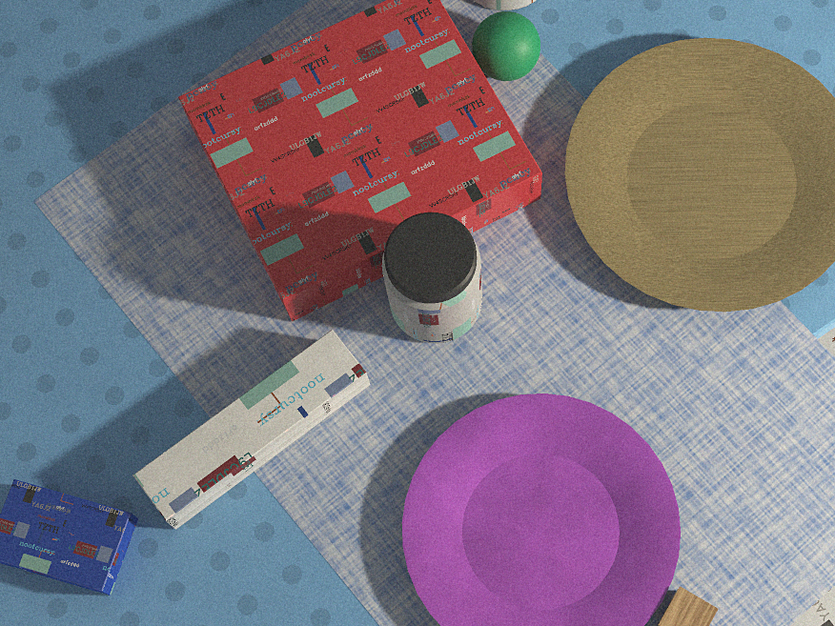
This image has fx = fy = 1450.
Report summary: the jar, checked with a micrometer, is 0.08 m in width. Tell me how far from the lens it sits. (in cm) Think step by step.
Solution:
True size = 8.0 cm (your figure)
Endpoints: (384, 279), (481, 275)
Size in pixels = √((481 - 384)² + (279 - 275)²) = 97 px
Depth = focal length · true size / size in pixels = 1450 · 8.0 / 97 = 119.6 cm
